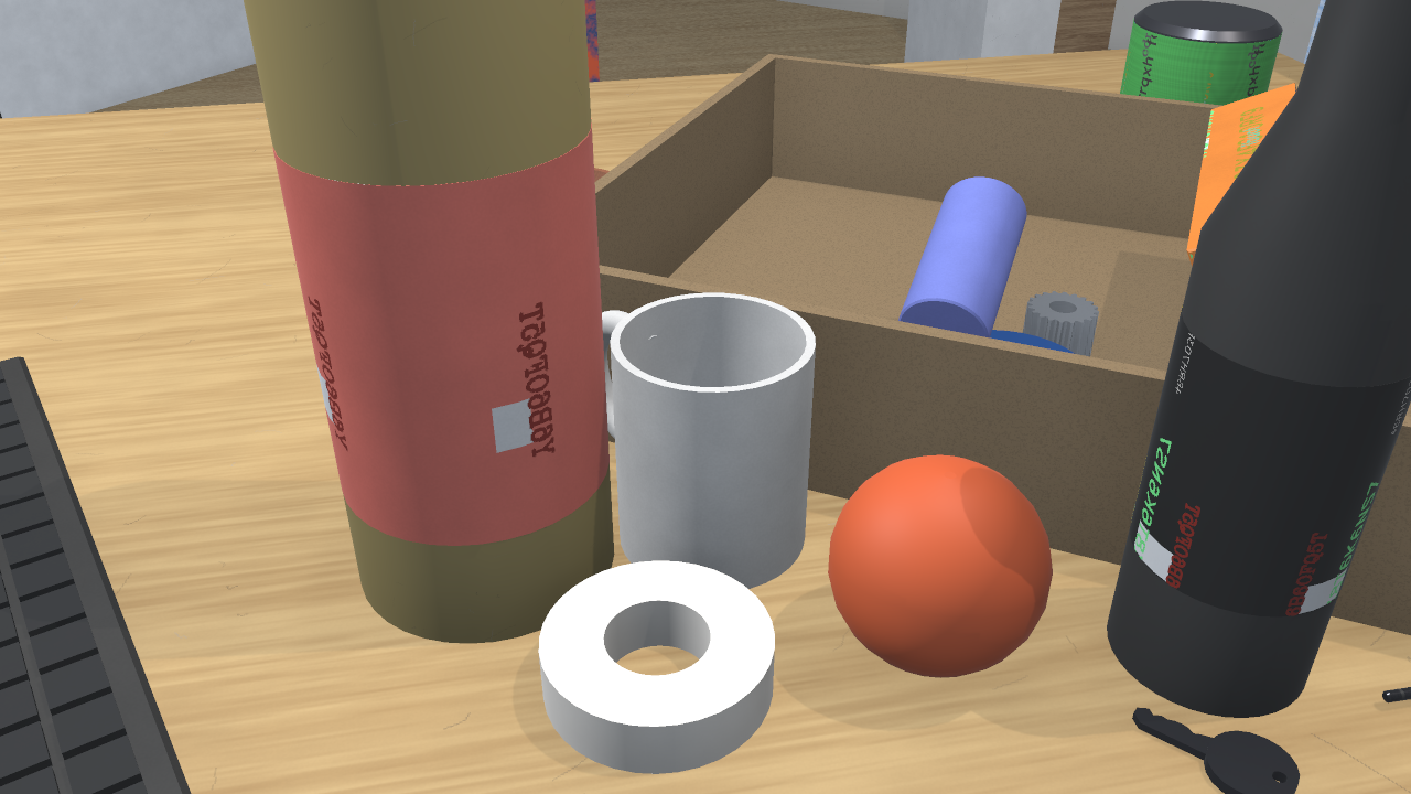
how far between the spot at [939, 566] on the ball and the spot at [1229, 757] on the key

The distance is about 0.1 m.

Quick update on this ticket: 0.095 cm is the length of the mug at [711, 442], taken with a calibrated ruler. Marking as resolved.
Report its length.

I think there's been a mix-up: it looks like 0.095 m, not 0.095 cm.

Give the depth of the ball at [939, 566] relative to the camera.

Around 0.325 m.

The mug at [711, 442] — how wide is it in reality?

0.063 m

